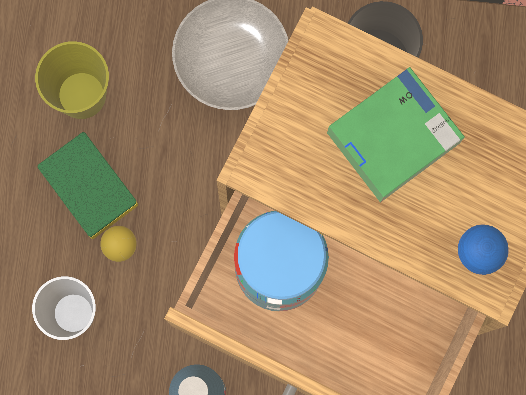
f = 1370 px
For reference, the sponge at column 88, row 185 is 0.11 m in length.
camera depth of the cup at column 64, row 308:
1.61 m
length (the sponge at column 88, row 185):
0.11 m
